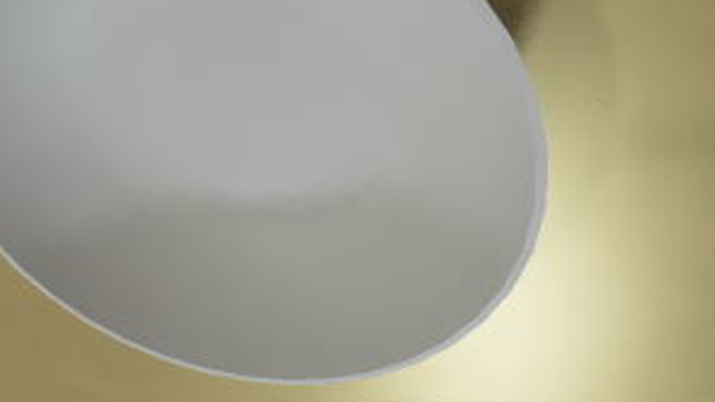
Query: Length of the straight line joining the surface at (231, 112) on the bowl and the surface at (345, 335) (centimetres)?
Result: 8.7 cm
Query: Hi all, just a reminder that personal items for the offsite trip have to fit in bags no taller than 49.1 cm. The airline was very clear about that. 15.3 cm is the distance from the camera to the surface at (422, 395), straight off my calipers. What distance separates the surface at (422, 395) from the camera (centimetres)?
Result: 15.3 cm
